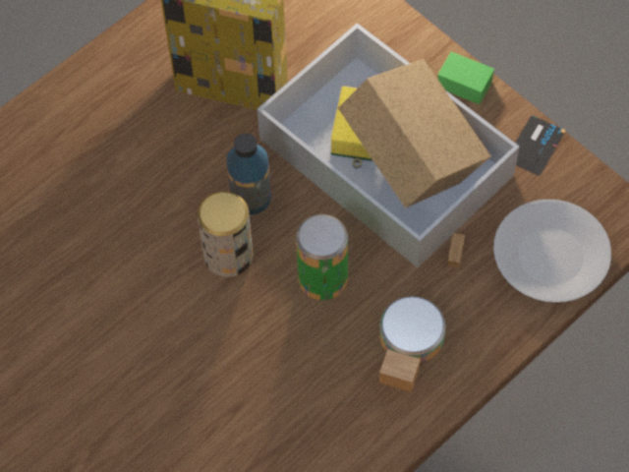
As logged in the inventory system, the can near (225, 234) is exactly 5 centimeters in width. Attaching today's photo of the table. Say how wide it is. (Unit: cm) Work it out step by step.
Physical size ≈ 5.0 cm, as given
So the width is 5.0 cm.
